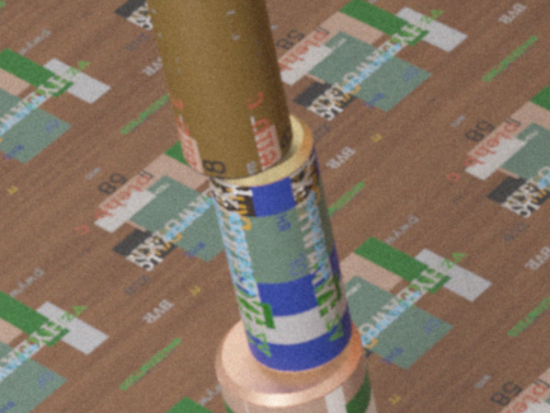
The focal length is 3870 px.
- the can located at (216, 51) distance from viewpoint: 6 ft
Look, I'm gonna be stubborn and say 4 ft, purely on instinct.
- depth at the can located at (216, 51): 6 ft
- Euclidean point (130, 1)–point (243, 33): 2 ft
